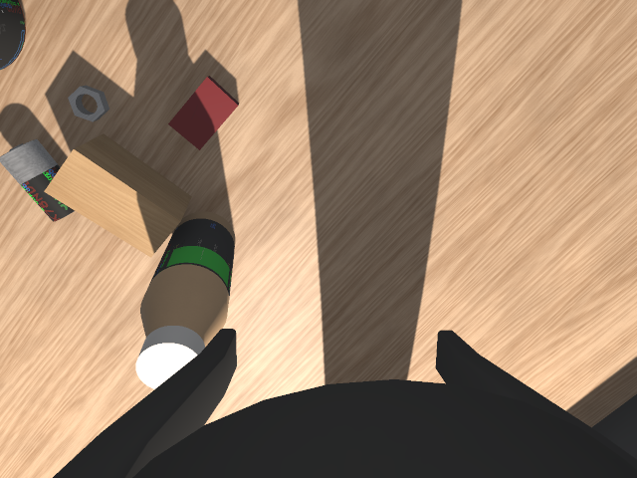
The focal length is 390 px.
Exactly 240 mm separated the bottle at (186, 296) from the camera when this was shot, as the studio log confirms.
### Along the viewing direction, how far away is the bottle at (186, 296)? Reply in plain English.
The stated value is 240 mm.

